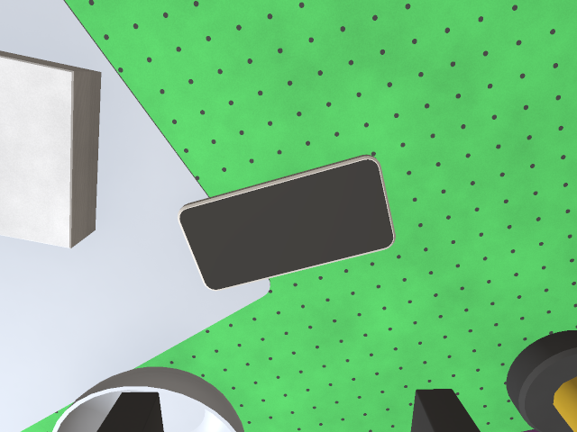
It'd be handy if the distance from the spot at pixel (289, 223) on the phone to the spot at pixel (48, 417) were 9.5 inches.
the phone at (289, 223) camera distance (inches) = 10.5
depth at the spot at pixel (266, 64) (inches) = 9.5
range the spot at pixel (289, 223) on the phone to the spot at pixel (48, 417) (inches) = 11.2
